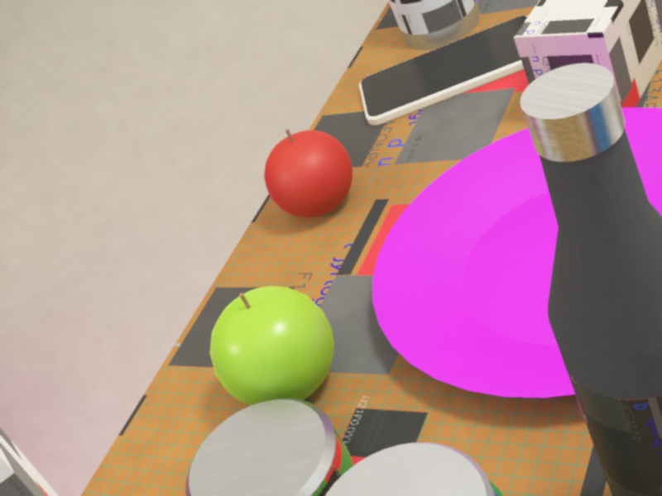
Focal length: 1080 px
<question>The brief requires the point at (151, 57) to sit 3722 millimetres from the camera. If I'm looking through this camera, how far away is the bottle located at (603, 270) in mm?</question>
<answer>366 millimetres.</answer>
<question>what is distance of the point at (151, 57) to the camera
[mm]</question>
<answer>3370 millimetres.</answer>
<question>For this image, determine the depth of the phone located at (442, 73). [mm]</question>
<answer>835 millimetres.</answer>
